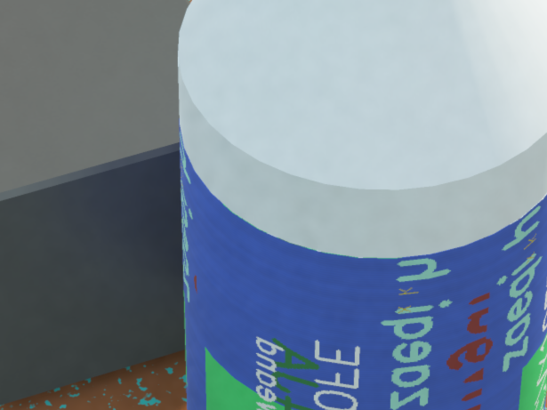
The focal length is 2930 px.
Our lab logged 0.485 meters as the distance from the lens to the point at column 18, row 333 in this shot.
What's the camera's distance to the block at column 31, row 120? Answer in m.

0.474

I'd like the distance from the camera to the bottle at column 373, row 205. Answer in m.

0.405

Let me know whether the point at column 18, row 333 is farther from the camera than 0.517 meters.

Nope.

